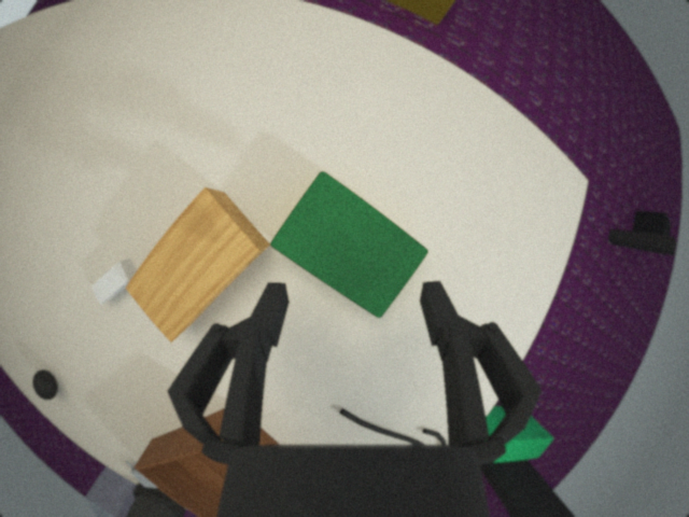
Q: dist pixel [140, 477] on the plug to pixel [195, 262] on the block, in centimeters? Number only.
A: 35.8
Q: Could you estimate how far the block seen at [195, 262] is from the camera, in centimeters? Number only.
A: 14.8
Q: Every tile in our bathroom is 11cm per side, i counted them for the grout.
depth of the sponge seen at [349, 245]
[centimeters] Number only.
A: 16.5
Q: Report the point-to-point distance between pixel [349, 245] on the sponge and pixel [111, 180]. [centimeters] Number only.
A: 21.7
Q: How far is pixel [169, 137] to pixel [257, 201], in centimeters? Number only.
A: 9.8
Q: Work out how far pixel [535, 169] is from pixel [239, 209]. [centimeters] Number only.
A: 26.6
